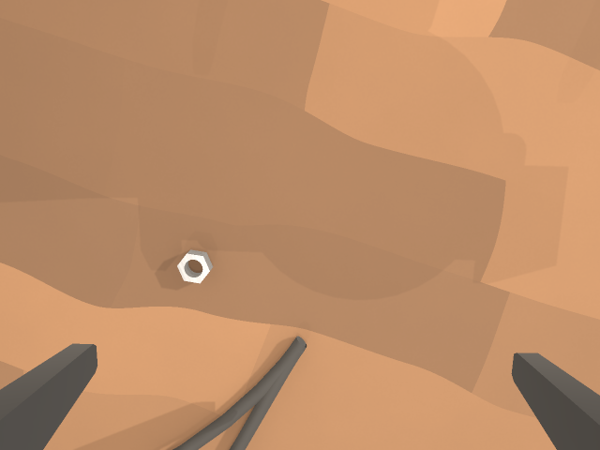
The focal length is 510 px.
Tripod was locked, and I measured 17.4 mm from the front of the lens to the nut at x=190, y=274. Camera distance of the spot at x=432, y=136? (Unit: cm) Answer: It's roughly 16.3 cm from the lens.
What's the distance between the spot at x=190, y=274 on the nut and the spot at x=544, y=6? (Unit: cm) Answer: The distance is about 13.8 cm.
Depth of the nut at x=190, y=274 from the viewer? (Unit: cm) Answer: About 17.4 cm, going by the photo. Is 17.4 mm a typo?
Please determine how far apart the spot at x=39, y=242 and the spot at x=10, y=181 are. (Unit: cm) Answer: 2.3 cm or so.
